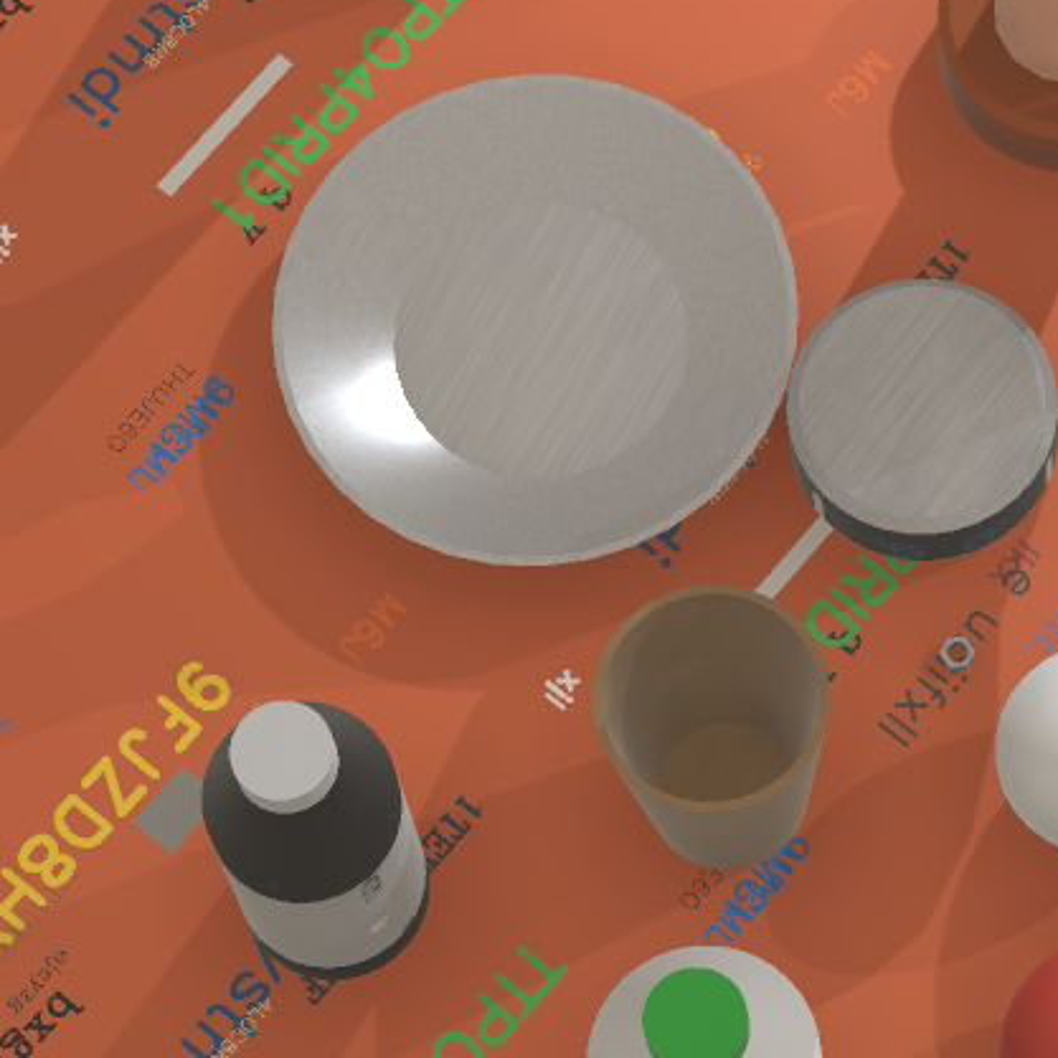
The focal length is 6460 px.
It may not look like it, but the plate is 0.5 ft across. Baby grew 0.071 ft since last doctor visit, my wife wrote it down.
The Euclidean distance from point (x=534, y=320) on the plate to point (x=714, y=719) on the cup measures 0.4 ft.
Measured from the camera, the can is 6.1 ft away.
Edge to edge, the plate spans 0.5 ft.
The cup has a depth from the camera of 6.1 ft.
